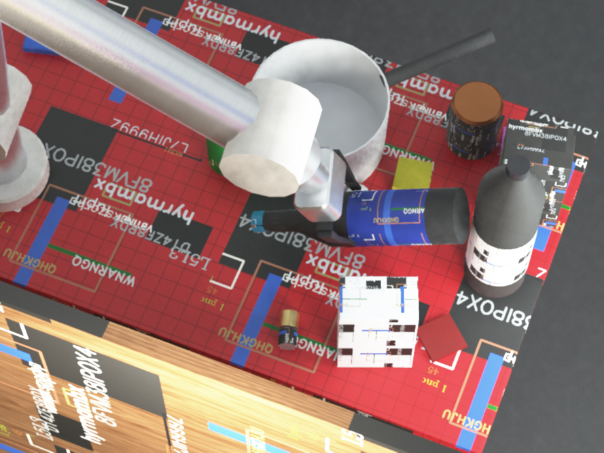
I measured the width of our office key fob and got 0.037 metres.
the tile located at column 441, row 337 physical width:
0.05 metres
